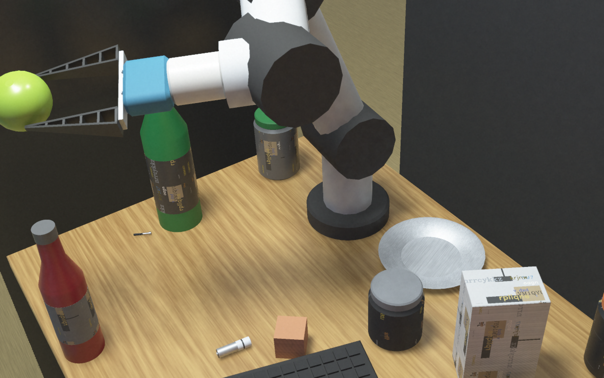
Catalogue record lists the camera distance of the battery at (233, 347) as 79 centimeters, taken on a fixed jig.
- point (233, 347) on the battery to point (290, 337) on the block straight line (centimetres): 6.6
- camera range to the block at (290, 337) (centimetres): 76.9
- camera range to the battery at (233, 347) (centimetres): 79
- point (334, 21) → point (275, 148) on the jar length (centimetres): 215.1
